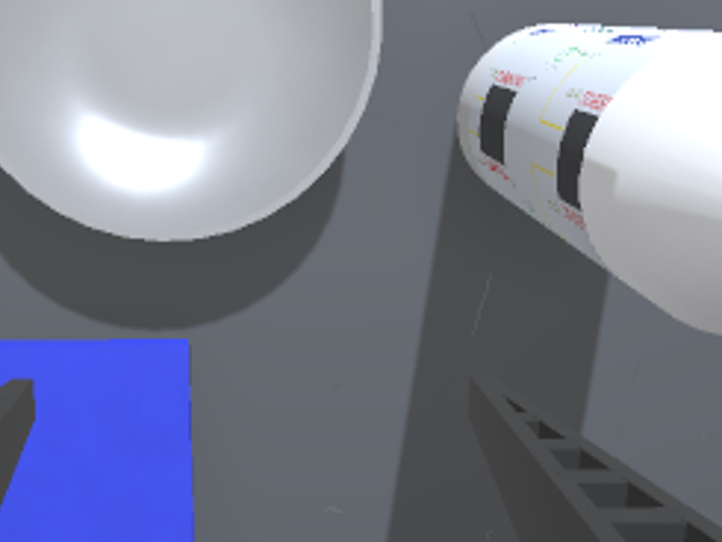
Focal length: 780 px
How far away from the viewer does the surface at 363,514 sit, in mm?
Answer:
349
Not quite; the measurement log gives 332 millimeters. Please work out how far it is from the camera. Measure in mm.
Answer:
332
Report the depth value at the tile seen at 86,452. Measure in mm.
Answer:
299
